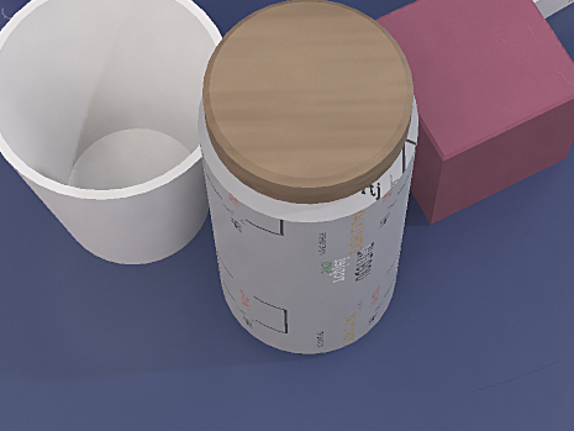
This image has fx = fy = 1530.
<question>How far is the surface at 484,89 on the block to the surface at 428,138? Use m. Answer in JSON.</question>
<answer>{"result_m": 0.026}</answer>
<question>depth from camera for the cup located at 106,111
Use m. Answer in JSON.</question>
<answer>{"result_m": 0.553}</answer>
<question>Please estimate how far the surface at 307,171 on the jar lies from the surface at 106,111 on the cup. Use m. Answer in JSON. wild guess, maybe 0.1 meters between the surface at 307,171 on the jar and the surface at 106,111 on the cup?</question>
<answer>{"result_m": 0.168}</answer>
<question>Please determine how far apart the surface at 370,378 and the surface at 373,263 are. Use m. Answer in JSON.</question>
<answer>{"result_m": 0.076}</answer>
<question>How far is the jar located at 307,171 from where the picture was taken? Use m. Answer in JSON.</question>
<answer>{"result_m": 0.403}</answer>
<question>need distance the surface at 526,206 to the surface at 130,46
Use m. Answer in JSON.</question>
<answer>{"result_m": 0.154}</answer>
